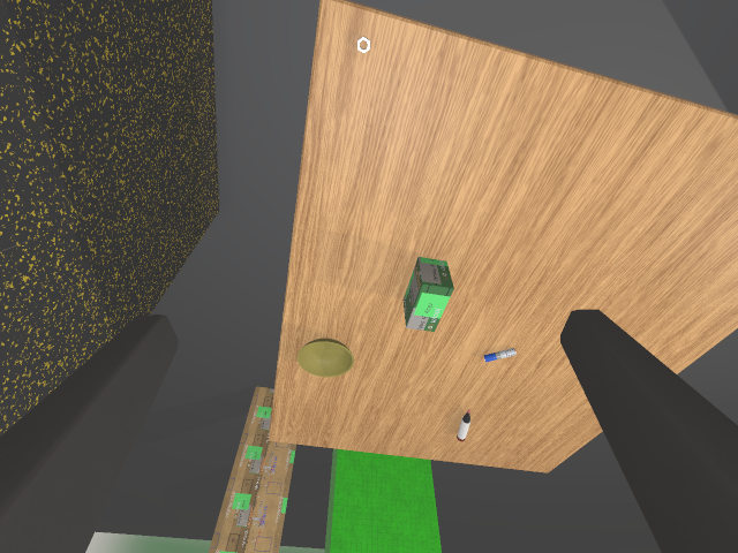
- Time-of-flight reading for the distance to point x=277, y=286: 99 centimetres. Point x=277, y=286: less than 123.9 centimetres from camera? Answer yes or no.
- yes
